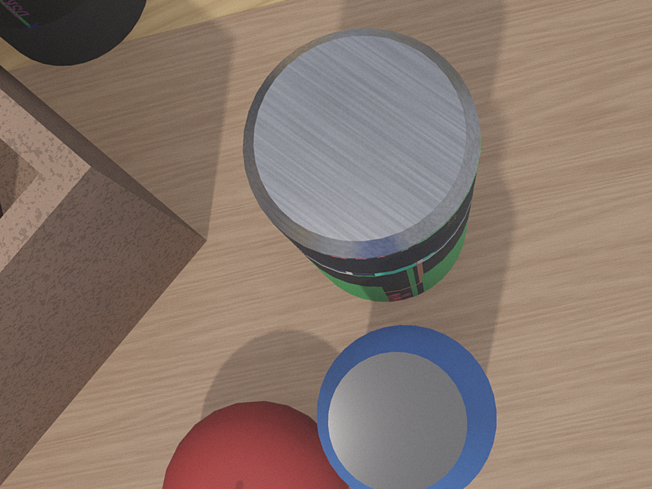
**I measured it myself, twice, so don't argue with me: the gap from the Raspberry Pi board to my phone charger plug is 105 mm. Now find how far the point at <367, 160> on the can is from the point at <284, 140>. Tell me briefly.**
Looks like 23 mm.

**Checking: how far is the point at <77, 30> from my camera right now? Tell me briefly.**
Somewhere near 347 mm.

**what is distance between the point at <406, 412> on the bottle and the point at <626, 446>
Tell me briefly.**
173 mm

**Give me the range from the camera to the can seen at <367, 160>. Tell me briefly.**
Estimated at 220 mm.

